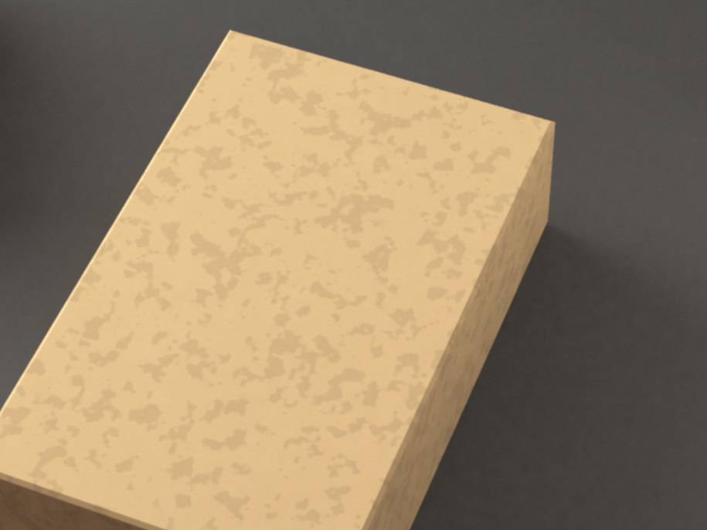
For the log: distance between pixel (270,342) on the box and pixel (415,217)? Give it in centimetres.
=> 4
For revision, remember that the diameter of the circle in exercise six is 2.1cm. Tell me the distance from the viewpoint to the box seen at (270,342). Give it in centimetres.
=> 39.6
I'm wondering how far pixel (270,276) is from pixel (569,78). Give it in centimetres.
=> 10.7
